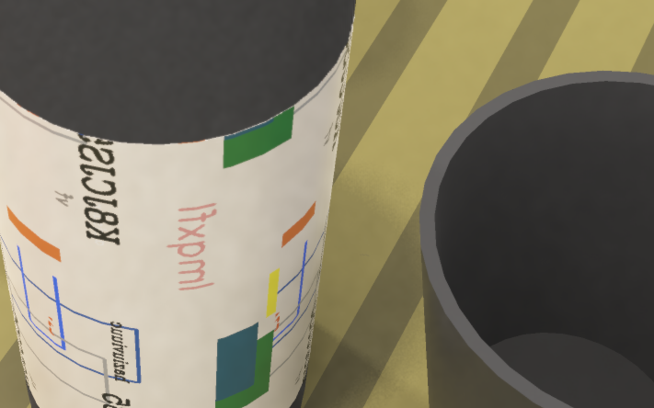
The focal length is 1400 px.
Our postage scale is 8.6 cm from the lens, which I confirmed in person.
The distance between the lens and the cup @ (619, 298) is 34.6 cm.
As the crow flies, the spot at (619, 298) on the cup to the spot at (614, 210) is 2.8 cm.
